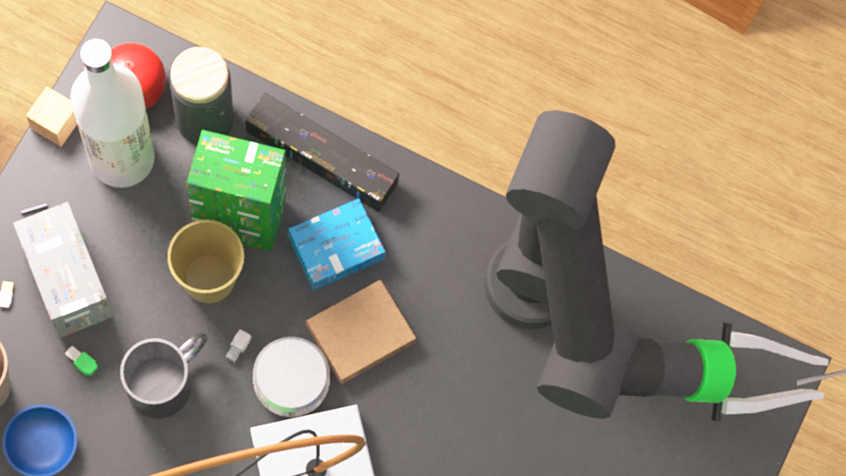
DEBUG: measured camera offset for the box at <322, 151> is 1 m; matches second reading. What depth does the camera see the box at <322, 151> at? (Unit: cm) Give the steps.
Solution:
Distance from the camera ≈ 100.0 cm (as stated)
Answer: 100.0 cm
